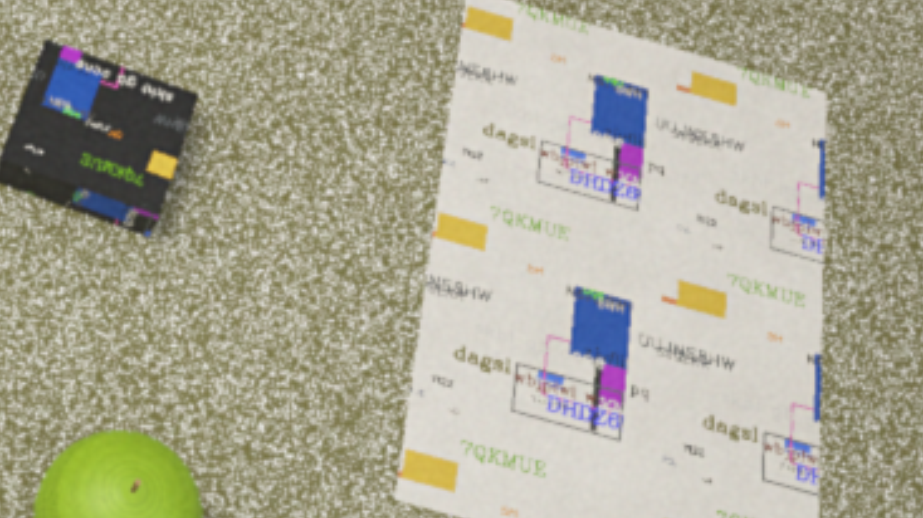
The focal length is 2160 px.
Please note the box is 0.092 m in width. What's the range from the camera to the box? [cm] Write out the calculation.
Physical span = 9.2 cm (as stated)
Opposite edges: (19, 109), (175, 166)
Apparent span = √((175 - 19)² + (166 - 109)²) = 166 px
Depth = focal length × physical span / apparent span = 2160 × 9.2 / 166 = 119.7 cm
